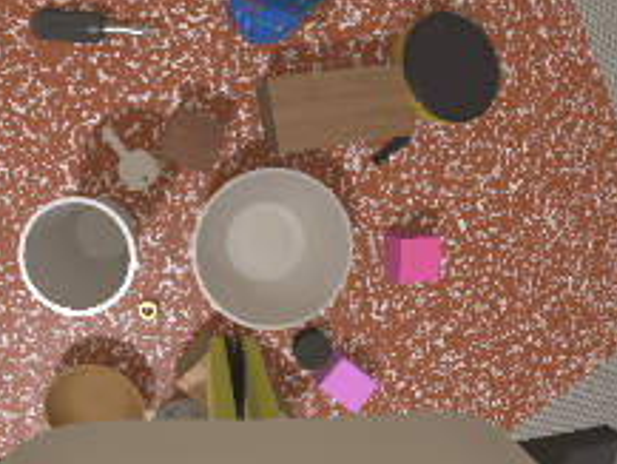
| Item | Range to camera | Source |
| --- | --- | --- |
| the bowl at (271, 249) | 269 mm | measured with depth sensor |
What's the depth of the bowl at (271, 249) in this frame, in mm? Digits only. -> 269
